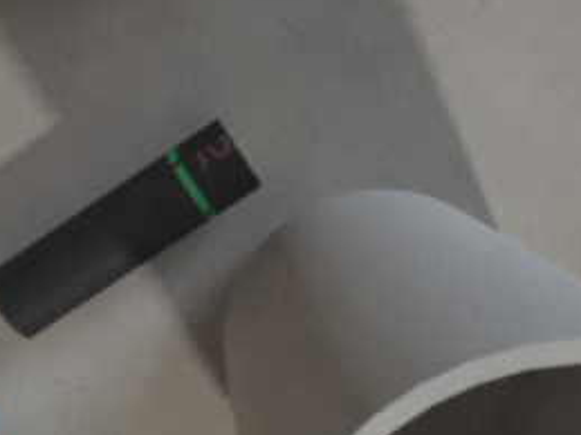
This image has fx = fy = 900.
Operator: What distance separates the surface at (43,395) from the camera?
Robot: Approx. 8.6 in.
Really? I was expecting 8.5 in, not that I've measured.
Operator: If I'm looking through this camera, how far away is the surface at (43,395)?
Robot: Approx. 8.6 in.
